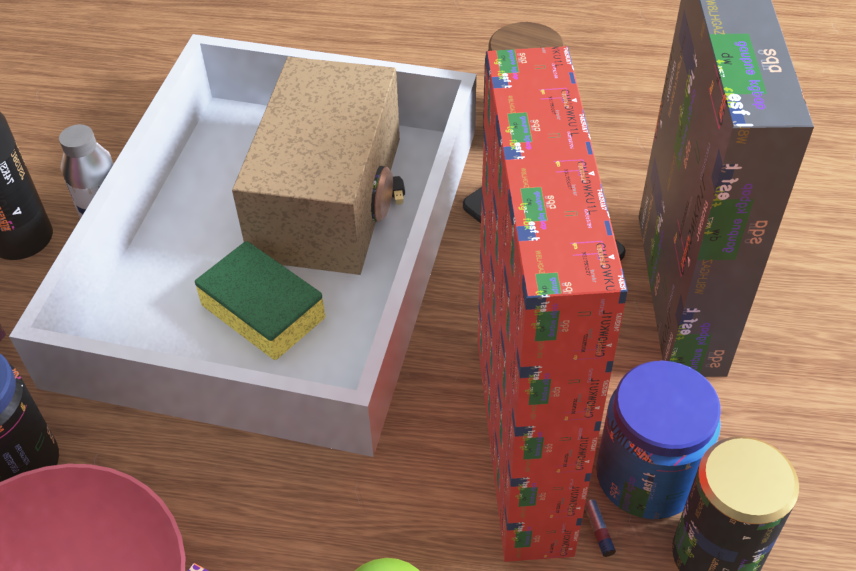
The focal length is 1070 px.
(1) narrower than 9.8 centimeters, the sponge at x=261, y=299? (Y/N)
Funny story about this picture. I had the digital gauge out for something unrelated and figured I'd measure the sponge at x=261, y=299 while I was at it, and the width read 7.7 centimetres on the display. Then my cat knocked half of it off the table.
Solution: Y.
